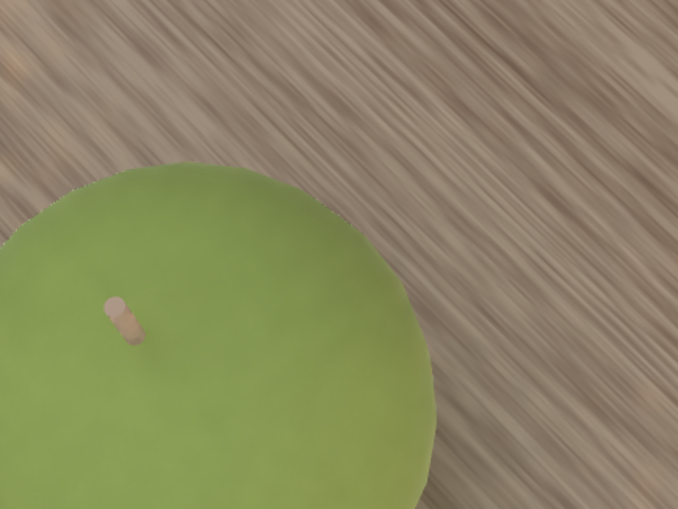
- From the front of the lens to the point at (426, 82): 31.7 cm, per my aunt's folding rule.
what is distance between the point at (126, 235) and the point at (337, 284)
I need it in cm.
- Measured in 3D, the distance from the point at (126, 235) to the point at (337, 284) is 2.7 cm.
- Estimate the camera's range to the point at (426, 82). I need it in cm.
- The z-distance from the camera to the point at (426, 82) is 31.7 cm.
